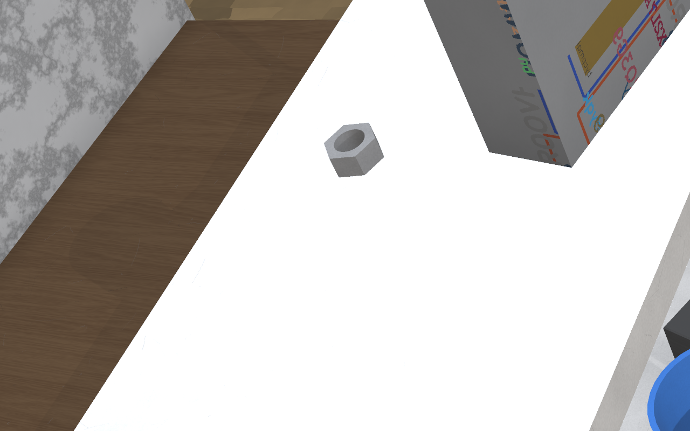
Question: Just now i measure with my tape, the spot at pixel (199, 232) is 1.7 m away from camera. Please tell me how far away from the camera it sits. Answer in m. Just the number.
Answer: 1.7

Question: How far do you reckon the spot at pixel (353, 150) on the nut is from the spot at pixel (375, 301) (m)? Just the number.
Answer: 0.08

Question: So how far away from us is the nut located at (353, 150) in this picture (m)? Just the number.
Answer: 0.66

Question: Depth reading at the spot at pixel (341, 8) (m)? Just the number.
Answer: 3.69

